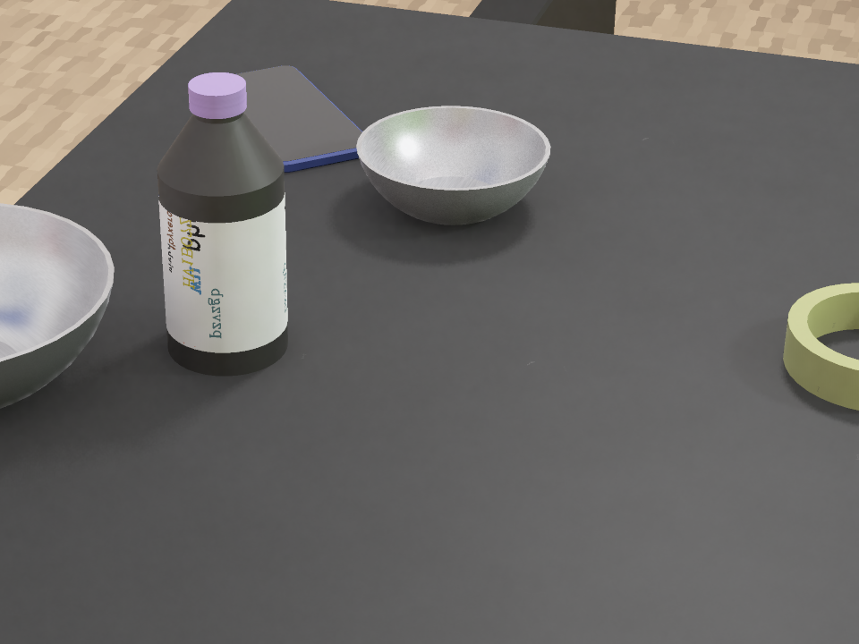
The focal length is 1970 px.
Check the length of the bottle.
Approximately 165 mm
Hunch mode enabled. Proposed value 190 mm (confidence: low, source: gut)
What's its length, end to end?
Approximately 165 mm
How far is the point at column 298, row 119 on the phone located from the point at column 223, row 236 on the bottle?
Approximately 323 mm
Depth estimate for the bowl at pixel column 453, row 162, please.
Approximately 1270 mm
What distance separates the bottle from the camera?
Approximately 1030 mm
